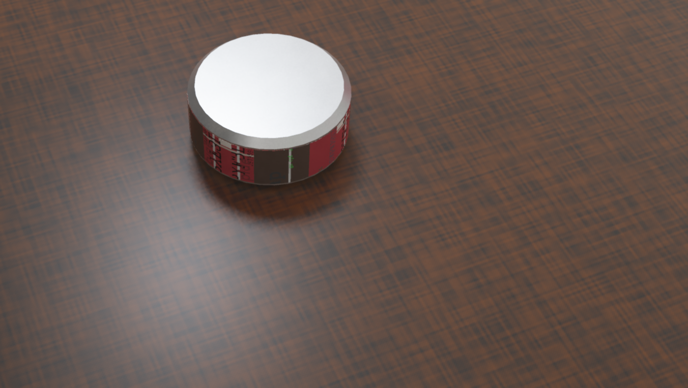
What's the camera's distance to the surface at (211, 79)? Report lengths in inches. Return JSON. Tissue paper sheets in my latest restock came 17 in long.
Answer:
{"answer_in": 24.9}
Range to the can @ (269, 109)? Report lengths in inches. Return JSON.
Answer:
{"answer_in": 24.4}
